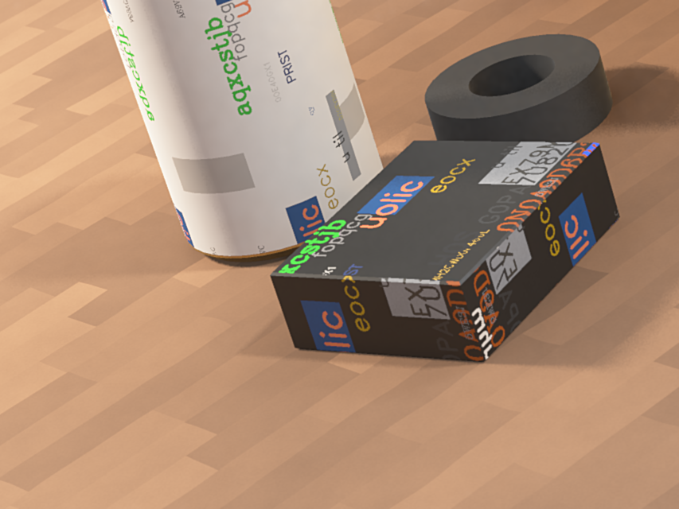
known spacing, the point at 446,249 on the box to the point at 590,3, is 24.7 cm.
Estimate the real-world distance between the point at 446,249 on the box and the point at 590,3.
24.7 cm

